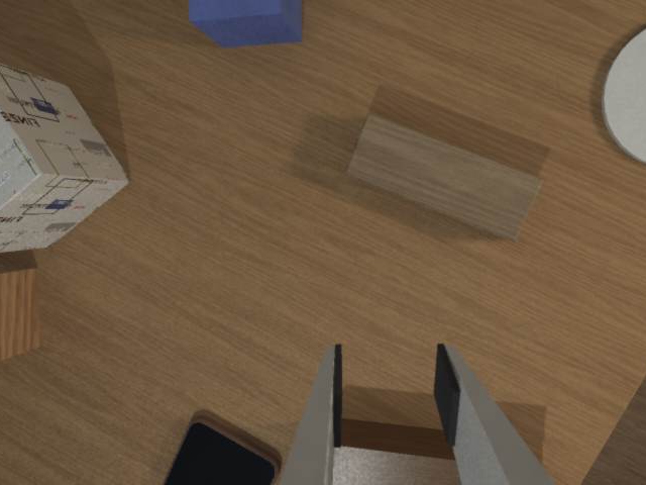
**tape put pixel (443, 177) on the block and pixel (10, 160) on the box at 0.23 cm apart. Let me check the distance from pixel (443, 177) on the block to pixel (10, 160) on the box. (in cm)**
I think there's been a mix-up: it looks like 25.2 cm, not 0.23 cm.

